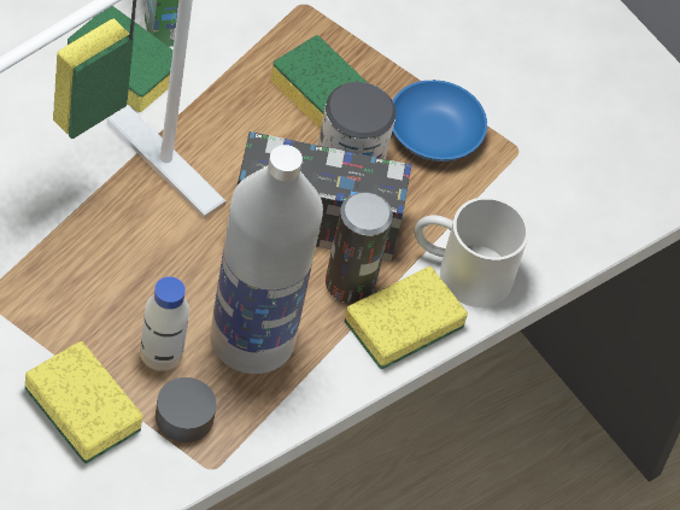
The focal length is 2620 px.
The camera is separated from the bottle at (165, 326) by 2.59 m.
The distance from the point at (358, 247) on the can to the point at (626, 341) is 0.79 m.
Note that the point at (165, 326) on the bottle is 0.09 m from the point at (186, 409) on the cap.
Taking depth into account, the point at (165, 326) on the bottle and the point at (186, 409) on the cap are 0.09 m apart.
